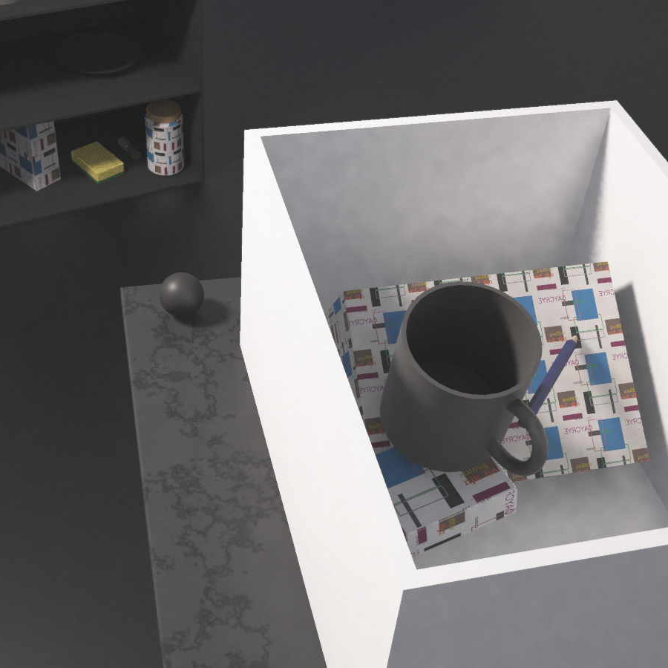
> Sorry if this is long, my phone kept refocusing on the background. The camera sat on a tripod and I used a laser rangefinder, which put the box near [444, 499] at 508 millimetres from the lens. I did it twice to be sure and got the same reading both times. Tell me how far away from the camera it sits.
508 millimetres
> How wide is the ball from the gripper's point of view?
around 28 millimetres
